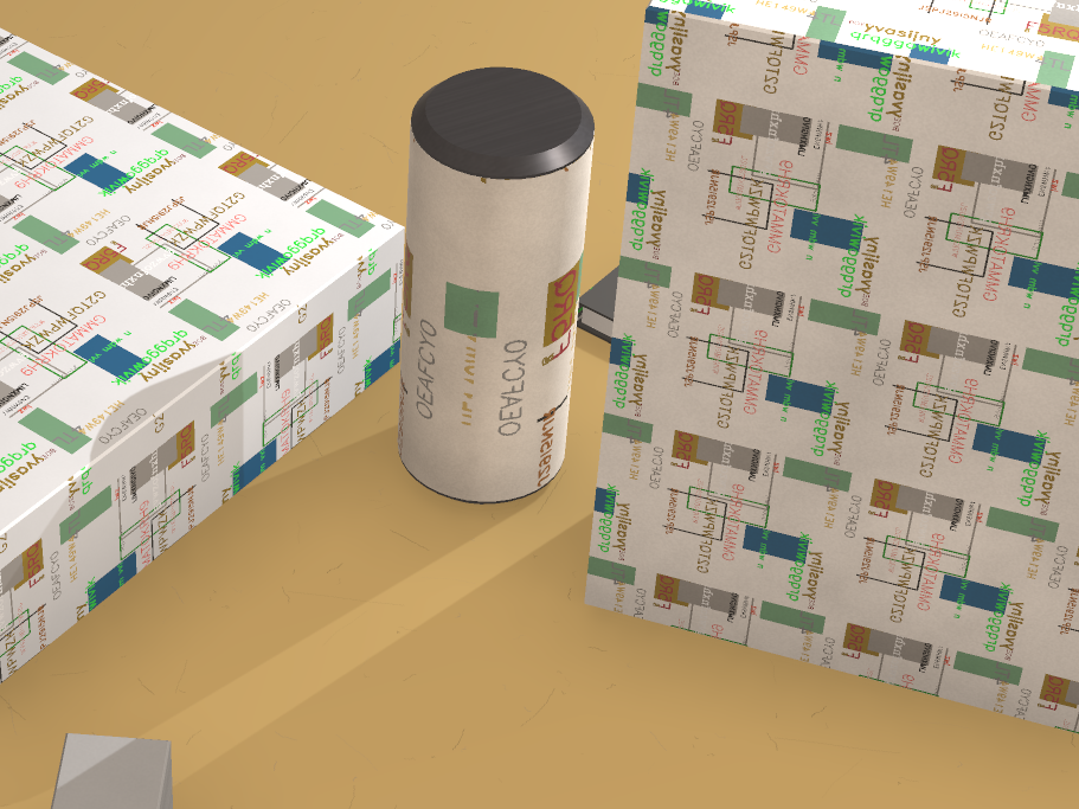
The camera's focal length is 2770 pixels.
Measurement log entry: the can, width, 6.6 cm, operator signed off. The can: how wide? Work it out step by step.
True span ≈ 6.6 cm (as stated)
Answer: 6.6 cm
